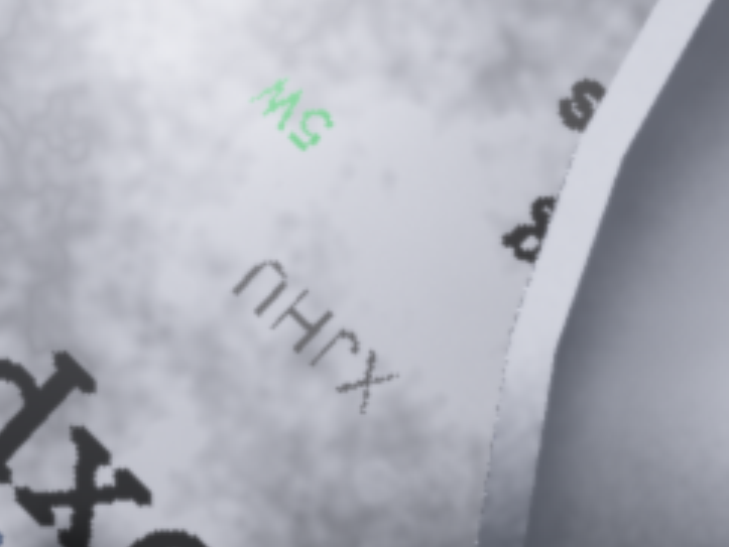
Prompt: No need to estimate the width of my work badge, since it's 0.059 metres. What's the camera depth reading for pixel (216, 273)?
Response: 0.153 metres

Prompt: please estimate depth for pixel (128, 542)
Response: 0.154 metres

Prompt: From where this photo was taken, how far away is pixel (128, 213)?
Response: 0.153 metres

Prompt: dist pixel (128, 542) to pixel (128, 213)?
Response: 0.041 metres

